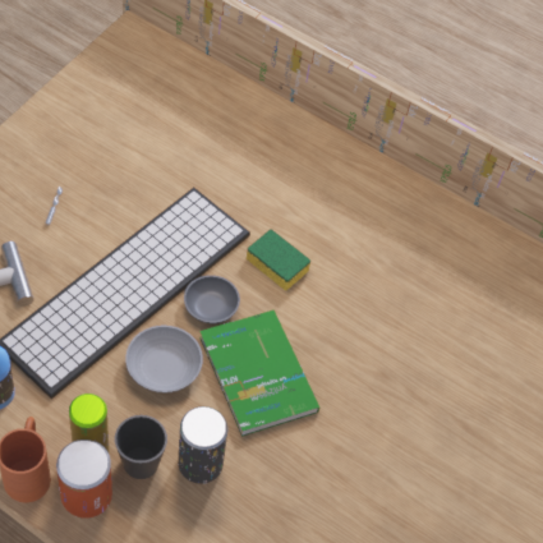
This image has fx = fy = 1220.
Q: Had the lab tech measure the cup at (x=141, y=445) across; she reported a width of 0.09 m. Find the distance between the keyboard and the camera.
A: 2.47 m from the camera.
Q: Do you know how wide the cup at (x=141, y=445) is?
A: 0.09 m, as you mentioned.
